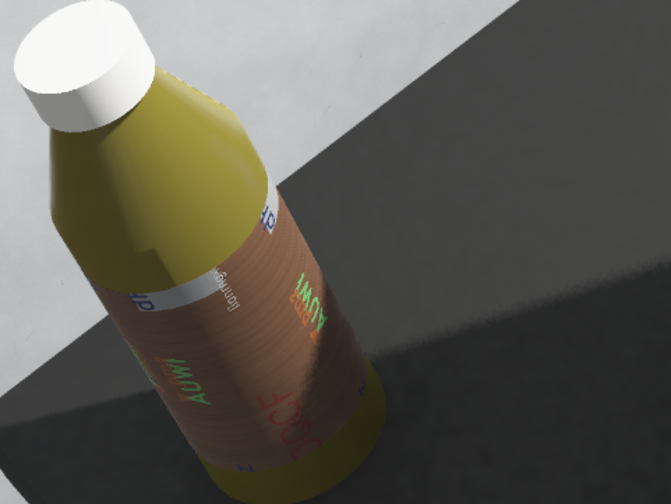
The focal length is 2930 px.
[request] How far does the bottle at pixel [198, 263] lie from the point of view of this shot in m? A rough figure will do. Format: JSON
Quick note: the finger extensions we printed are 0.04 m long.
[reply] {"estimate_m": 0.69}
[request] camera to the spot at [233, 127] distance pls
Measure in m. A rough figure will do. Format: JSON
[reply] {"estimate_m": 0.7}
